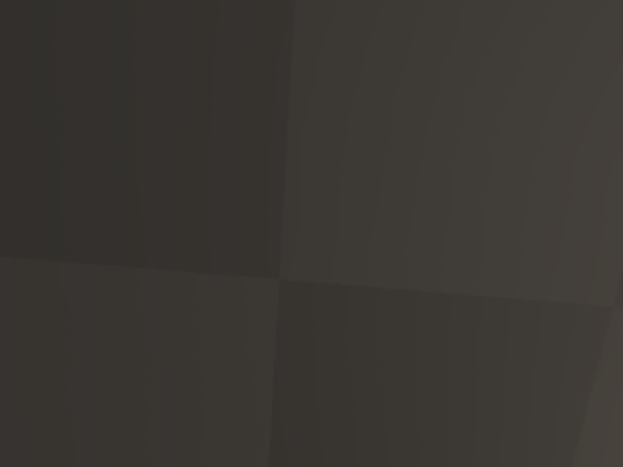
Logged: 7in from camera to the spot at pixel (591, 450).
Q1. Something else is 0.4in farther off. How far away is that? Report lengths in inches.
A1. 7.4in

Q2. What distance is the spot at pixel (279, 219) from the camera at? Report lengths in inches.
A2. 6.1in

